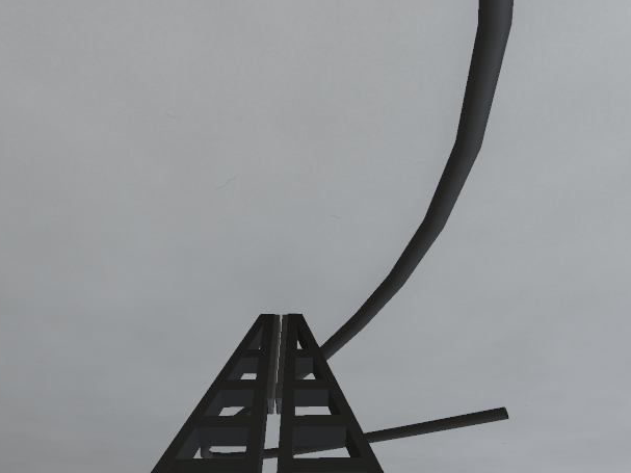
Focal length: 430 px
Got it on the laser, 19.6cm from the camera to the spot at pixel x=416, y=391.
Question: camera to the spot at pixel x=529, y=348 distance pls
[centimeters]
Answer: 16.4cm.

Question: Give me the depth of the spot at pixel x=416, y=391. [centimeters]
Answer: 19.6cm.

